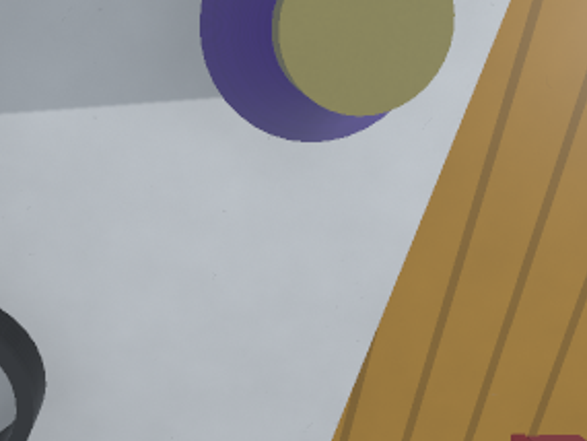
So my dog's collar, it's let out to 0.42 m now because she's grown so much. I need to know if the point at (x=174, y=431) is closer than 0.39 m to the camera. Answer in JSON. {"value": true}
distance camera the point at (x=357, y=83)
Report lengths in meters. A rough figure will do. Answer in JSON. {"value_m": 0.12}
